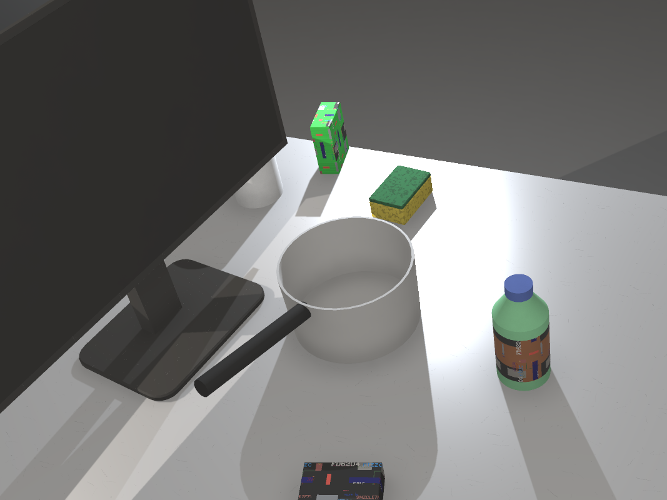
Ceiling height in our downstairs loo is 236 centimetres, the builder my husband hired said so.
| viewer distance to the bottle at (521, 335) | 97.6 centimetres. |
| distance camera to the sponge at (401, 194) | 128.9 centimetres. |
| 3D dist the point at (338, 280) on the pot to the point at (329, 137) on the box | 25.6 centimetres. |
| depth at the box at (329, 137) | 136.9 centimetres. |
